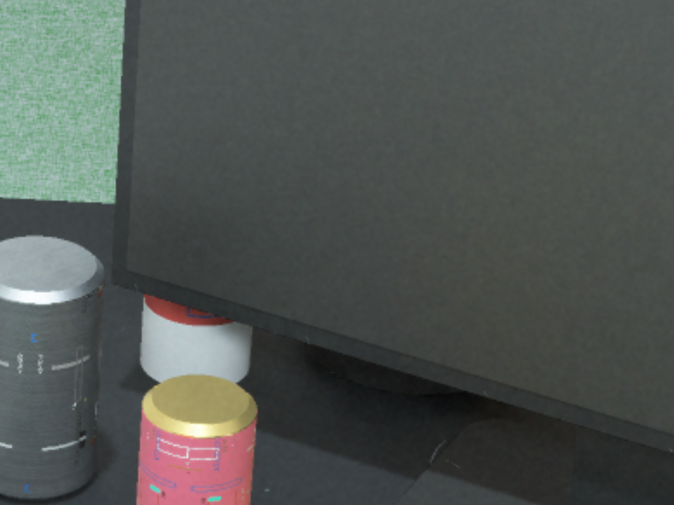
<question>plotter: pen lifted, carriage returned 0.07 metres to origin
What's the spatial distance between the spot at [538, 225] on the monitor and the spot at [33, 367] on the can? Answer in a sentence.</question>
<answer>Going straight from the spot at [538, 225] on the monitor to the spot at [33, 367] on the can covers 0.26 metres.</answer>
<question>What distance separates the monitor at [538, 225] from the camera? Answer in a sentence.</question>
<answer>Along the camera's viewing axis, the monitor at [538, 225] is 1.64 metres out.</answer>
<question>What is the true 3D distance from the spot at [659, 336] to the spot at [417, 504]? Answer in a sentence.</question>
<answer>A straight line from the spot at [659, 336] to the spot at [417, 504] would be 0.17 metres long.</answer>
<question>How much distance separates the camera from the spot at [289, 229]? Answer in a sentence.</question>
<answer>The z-distance from the camera to the spot at [289, 229] is 1.71 metres.</answer>
